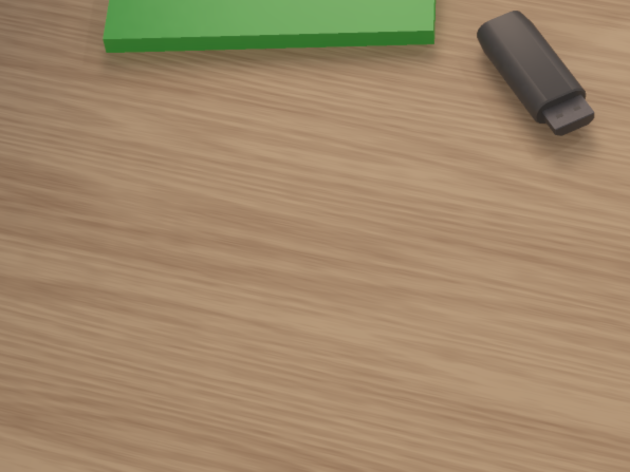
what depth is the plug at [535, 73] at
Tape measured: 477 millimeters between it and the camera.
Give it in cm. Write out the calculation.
Depth = 47.7 cm (from the question)
Answer: 47.7 cm
